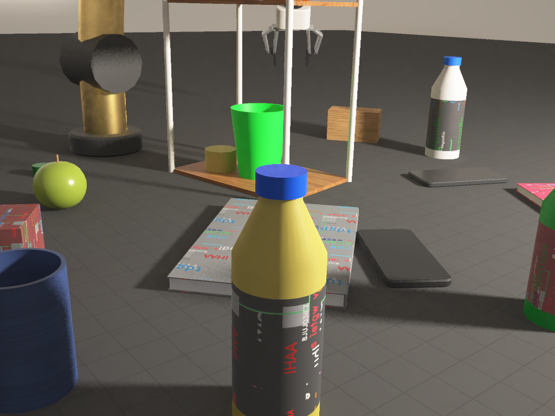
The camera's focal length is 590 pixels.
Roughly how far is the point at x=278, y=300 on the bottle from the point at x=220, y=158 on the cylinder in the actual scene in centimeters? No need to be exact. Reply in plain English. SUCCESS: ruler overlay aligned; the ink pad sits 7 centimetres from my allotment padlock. About 61 centimetres.
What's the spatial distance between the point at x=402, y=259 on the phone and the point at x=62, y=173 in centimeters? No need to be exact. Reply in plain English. I get 43 centimetres.
